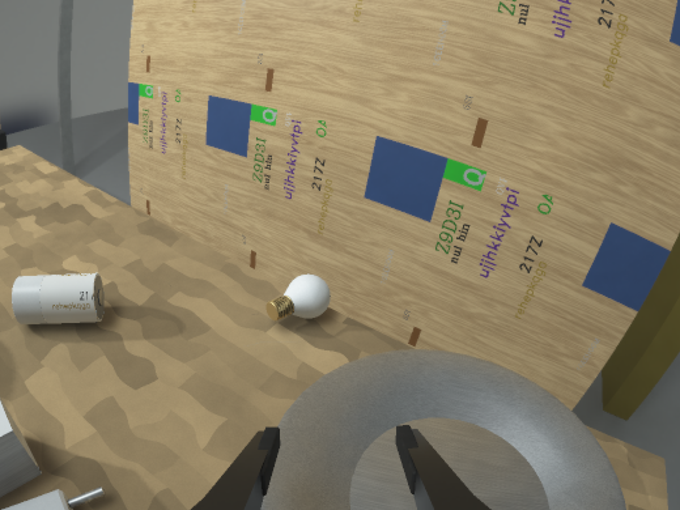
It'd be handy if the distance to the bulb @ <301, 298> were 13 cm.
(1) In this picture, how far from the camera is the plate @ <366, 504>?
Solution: approximately 16.5 cm
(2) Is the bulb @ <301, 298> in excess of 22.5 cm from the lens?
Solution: yes
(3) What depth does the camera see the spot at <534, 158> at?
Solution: approximately 41.2 cm
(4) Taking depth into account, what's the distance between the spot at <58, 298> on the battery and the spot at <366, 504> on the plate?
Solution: approximately 21.7 cm
